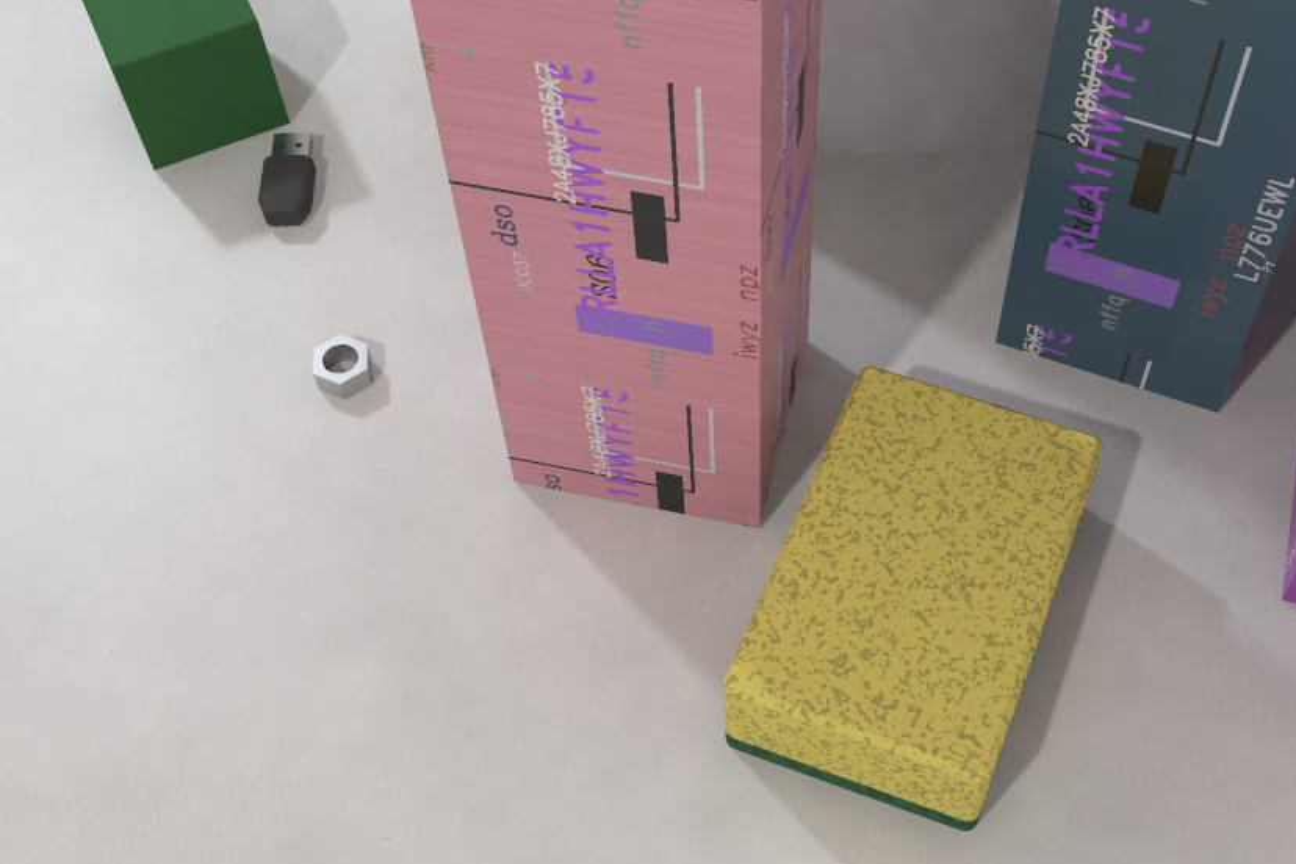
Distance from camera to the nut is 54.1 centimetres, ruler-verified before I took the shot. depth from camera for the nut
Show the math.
Depth = 54.1 cm (given)
Answer: 54.1 cm
